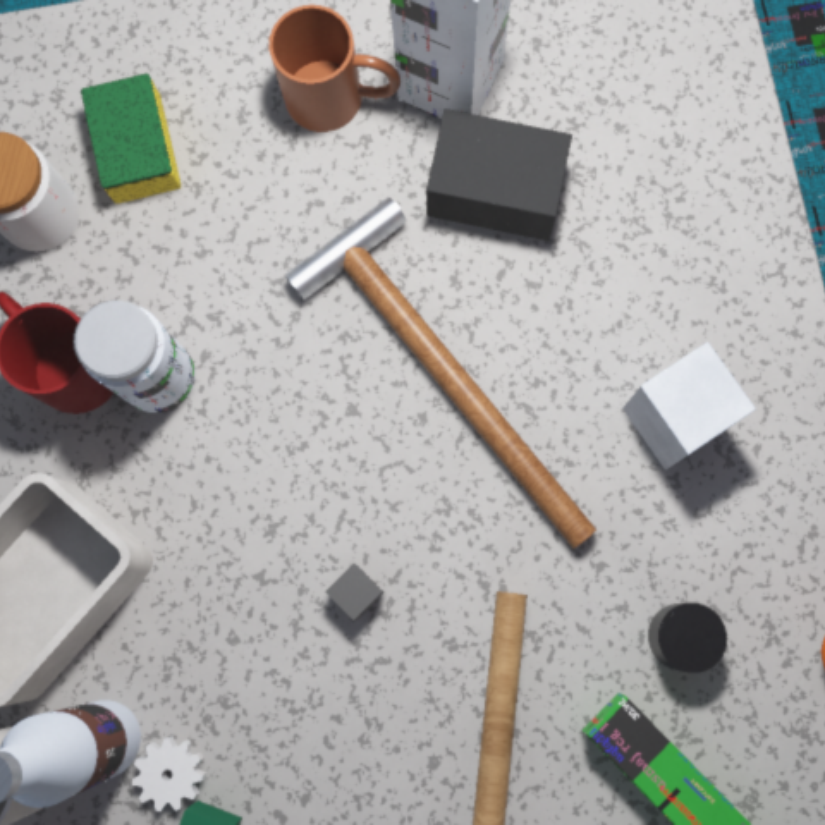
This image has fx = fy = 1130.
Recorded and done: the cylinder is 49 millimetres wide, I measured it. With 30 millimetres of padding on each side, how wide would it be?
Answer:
That comes to 109 millimetres.
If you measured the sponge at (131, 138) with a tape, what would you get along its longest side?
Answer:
It's 82 millimetres long.
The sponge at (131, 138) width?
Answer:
52 millimetres wide.
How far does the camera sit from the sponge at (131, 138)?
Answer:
The camera is 789 millimetres from the sponge at (131, 138).
